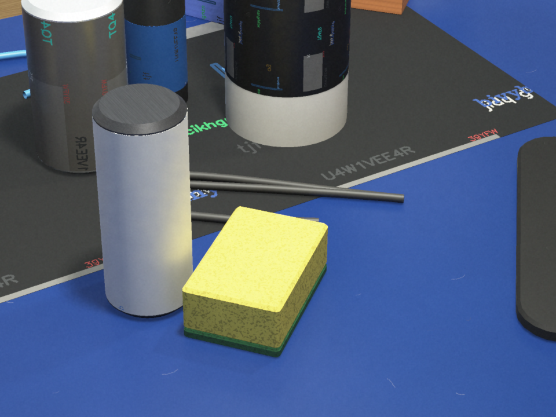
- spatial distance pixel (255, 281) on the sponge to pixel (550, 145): 11 inches
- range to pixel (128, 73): 42.5 inches
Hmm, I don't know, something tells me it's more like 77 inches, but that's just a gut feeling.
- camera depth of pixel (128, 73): 42.5 inches
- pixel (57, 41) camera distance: 37.7 inches
